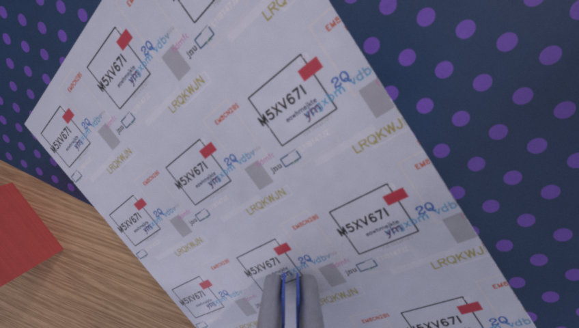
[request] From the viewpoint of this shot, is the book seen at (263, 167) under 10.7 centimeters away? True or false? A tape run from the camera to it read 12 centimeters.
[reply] false
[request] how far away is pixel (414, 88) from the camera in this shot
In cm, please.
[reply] 11.6 centimeters from the camera.
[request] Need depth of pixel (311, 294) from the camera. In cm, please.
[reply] 11.4 centimeters.
